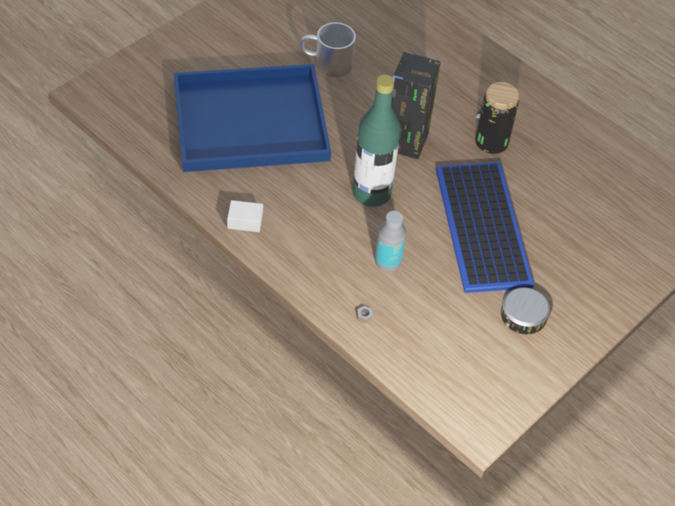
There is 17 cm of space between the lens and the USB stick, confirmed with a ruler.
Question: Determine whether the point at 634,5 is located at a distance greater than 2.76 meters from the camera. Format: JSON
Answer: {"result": true}

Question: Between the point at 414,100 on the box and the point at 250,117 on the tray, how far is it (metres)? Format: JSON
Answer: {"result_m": 0.36}

